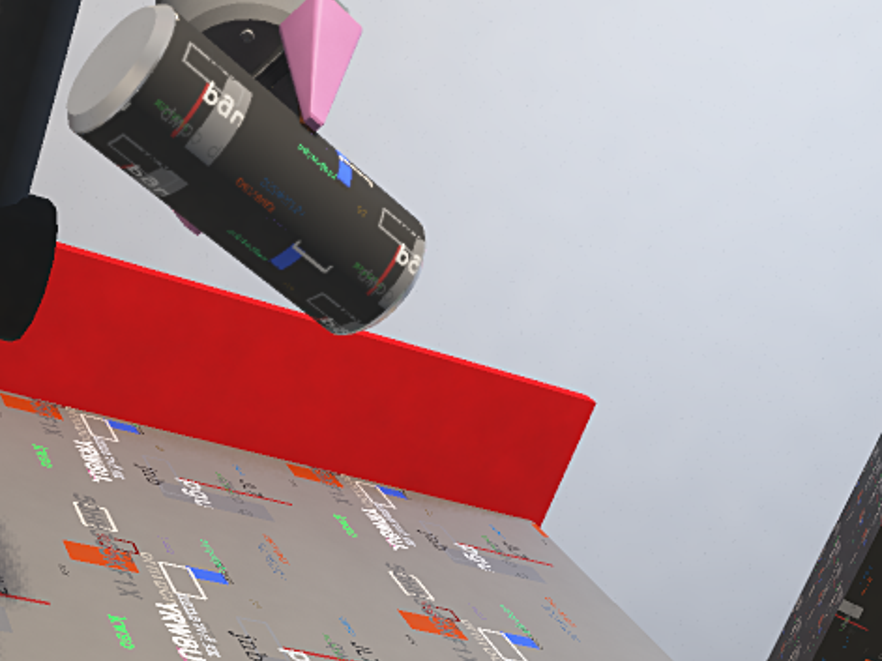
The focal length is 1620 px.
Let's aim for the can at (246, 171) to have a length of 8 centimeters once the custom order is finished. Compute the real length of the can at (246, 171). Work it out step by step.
Depth ~ 56.8 cm
Edge pixels: (95, 48), (405, 296)
Size in the image = sqrt((405 - 95)**2 + (296 - 48)**2) = 397 px
Real size = depth * size in the image / focal length = 56.8 * 397 / 1620 = 13.9 cm
